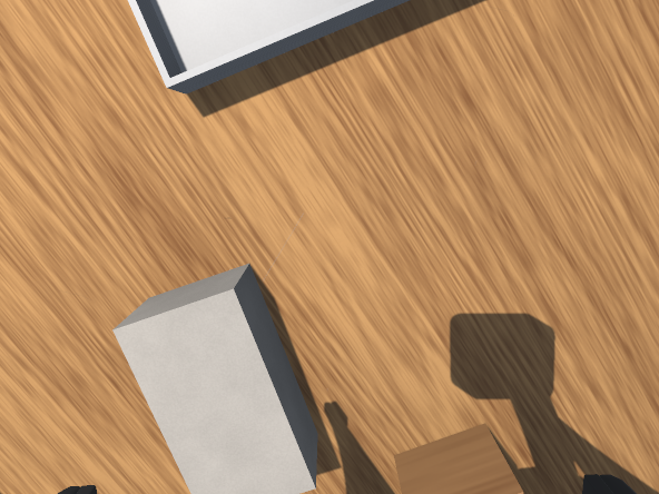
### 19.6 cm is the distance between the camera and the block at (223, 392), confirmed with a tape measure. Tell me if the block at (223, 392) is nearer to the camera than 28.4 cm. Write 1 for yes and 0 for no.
1

